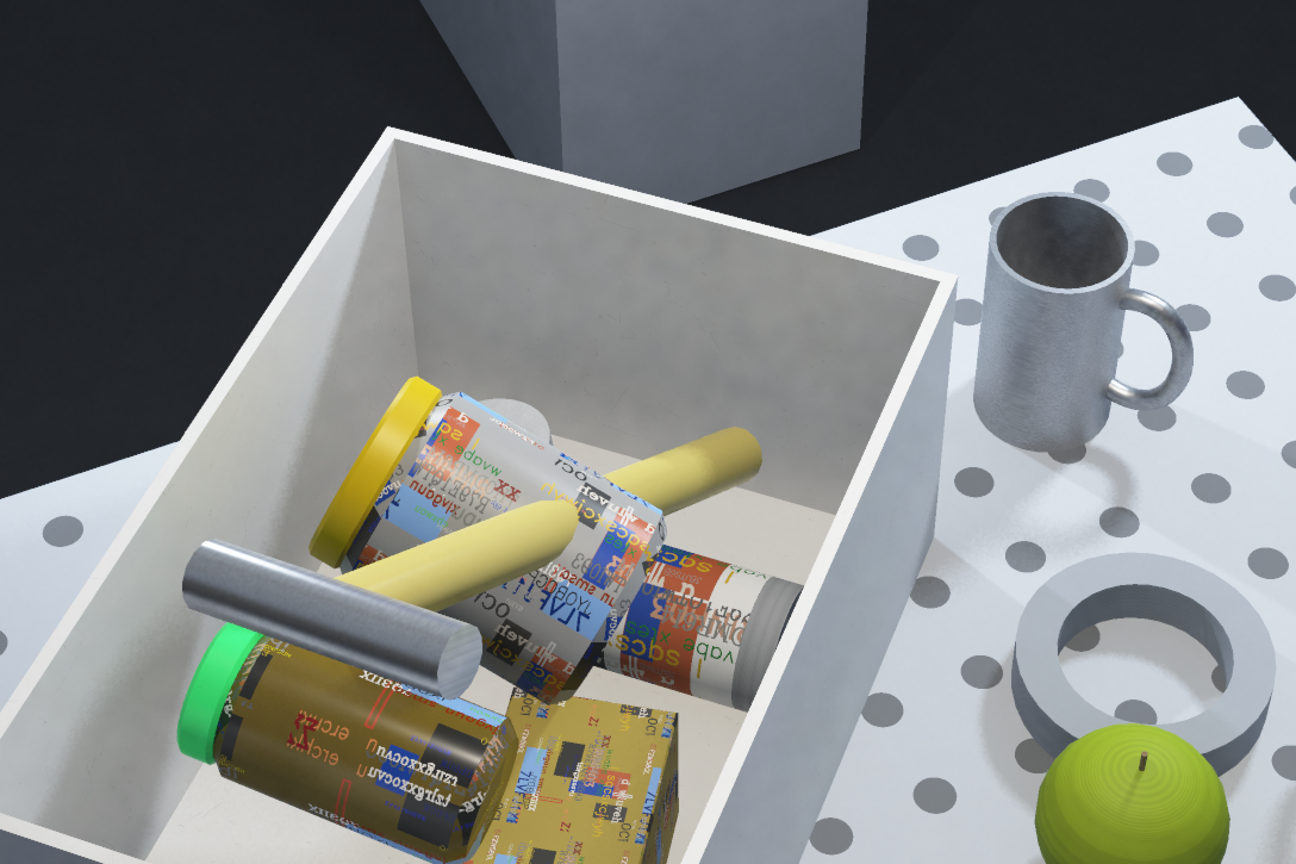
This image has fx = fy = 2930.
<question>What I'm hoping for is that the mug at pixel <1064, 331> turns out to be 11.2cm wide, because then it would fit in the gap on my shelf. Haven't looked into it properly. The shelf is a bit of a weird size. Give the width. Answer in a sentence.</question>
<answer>The width across the mug at pixel <1064, 331> works out to 9.4cm.</answer>
